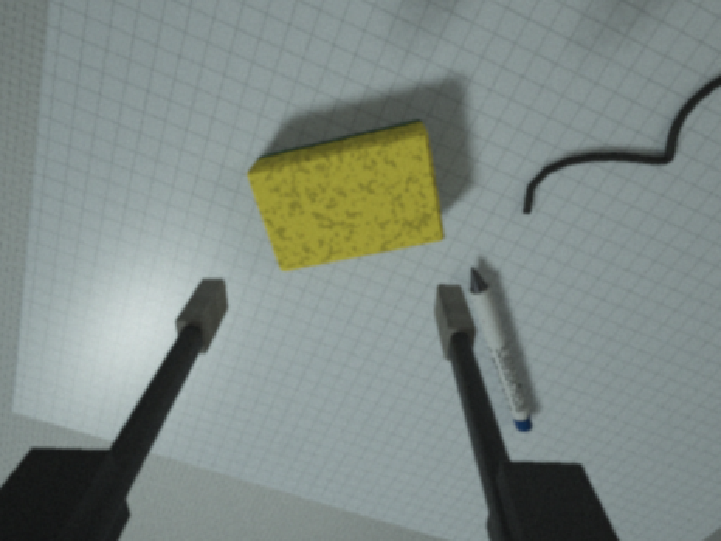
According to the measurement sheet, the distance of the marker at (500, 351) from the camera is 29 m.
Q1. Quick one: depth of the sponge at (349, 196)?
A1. 22.8 cm

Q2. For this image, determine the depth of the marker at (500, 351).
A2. That 29 m doesn't fit this picture. I'd estimate 29.2 cm.

